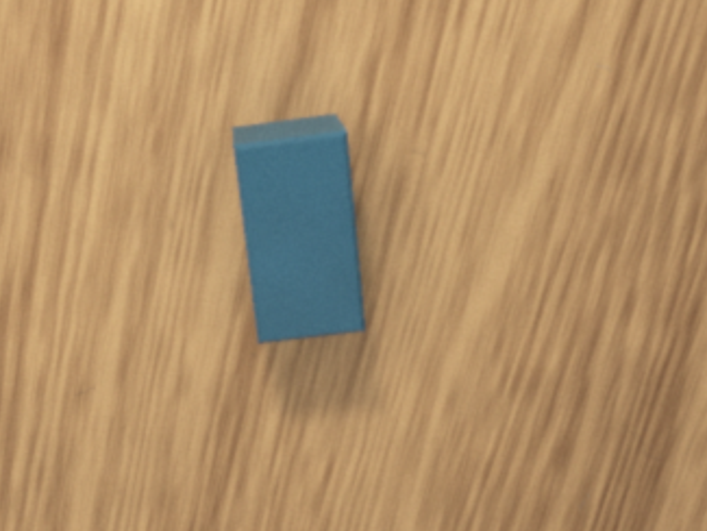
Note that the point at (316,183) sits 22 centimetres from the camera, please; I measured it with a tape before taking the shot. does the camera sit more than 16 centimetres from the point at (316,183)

yep

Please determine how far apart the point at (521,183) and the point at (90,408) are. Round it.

In the real scene, the point at (521,183) and the point at (90,408) are separated by 12 centimetres, point to point.

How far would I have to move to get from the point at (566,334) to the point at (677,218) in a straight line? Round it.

The distance from the point at (566,334) to the point at (677,218) is 4 centimetres.

